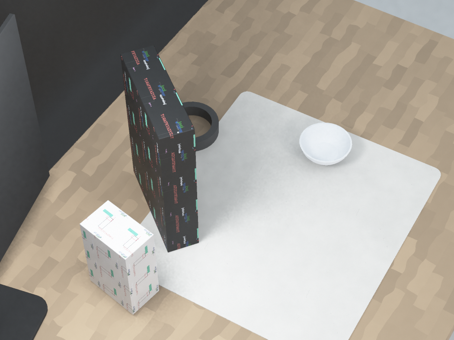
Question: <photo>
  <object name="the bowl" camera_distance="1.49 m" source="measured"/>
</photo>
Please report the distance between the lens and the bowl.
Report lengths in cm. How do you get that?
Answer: Depth = 149.0 cm (from the question)
So the depth is 149.0 cm.
